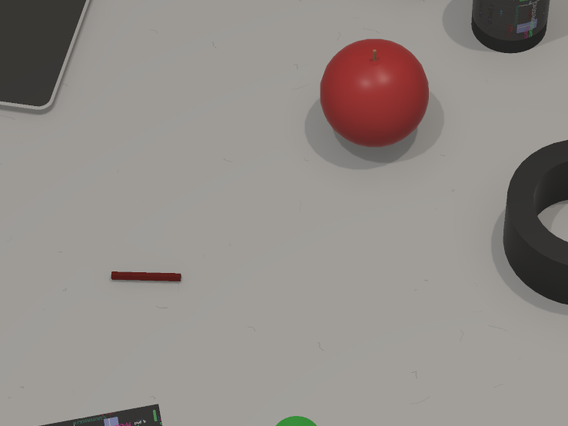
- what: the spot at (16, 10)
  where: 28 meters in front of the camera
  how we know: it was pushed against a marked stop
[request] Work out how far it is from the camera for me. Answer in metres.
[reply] It looks closer to 1.46 meters, so I'd double-check that 28 meters.
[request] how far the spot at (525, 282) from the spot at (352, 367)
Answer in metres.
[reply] 0.14 meters
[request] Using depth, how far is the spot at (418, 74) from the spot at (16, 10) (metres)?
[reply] 0.34 meters
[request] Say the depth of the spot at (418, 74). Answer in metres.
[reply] 1.33 meters
